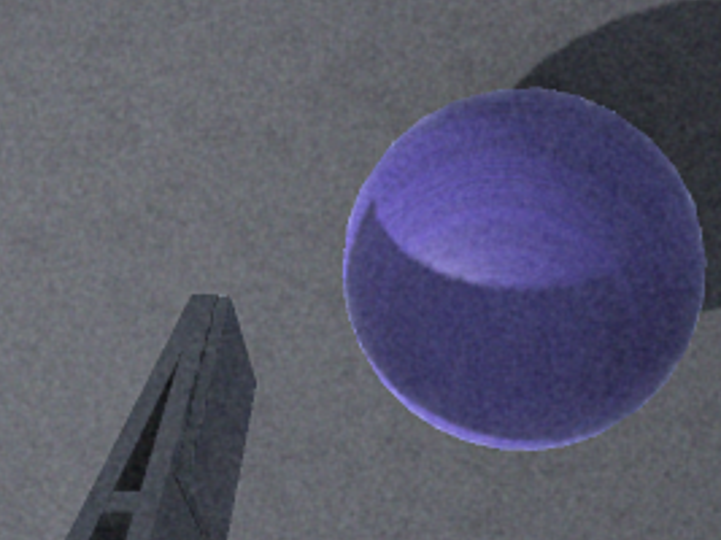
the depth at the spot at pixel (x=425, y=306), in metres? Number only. 0.123
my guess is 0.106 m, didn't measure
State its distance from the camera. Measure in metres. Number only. 0.123
